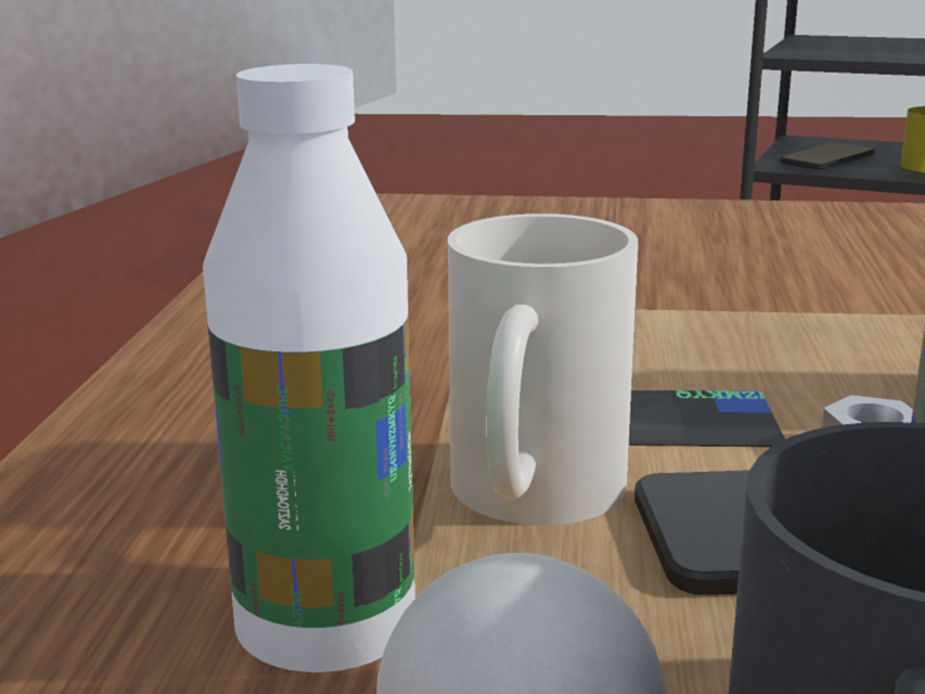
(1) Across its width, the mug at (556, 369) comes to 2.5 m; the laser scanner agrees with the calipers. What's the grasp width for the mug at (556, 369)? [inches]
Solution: I think there's been a mix-up: it looks like 2.5 inches, not 2.5 m.
